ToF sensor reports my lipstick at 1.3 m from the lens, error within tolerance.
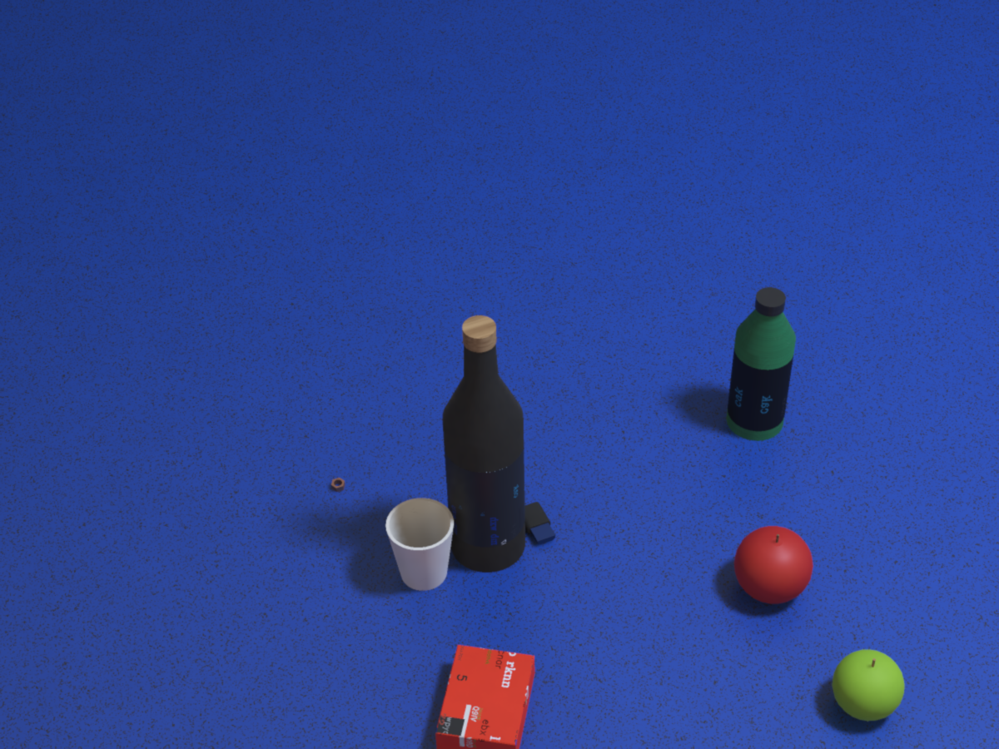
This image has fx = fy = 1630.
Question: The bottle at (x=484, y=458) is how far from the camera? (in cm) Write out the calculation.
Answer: True span ≈ 7.4 cm
Edges: (443, 444), (522, 443)
Span in the image = √((522 − 443)² + (444 − 443)²) = 79 px
Depth = focal length × true span ÷ span in the image = 1630 × 7.4 ÷ 79 = 152.7 cm
